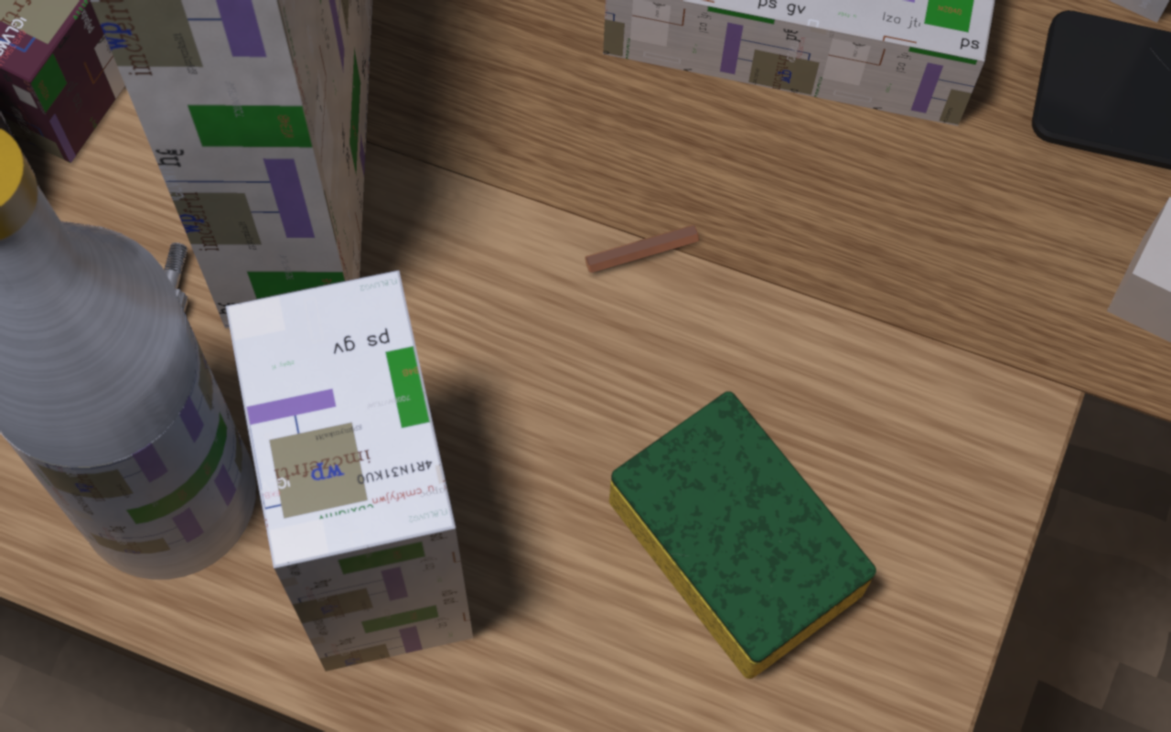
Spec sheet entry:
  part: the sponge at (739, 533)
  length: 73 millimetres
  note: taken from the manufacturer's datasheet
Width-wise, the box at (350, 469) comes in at 45 millimetres.
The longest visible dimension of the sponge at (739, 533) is 73 millimetres.
